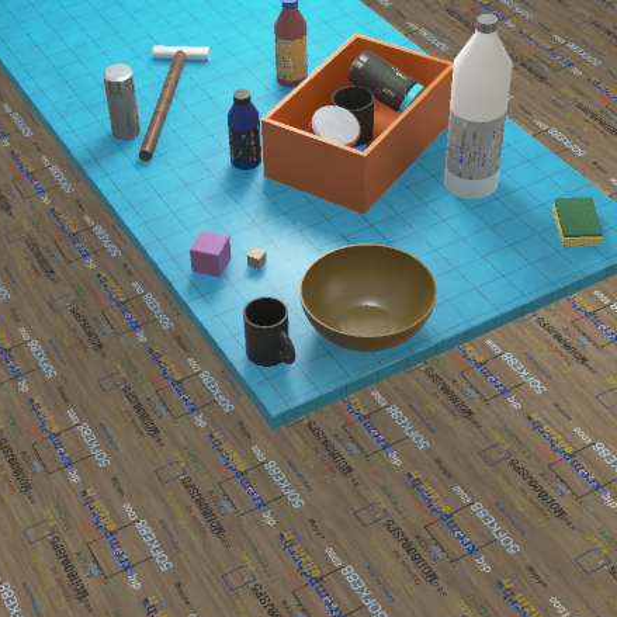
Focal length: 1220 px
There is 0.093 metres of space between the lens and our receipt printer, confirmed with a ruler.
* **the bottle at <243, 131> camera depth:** 2.08 metres
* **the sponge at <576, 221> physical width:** 0.06 metres
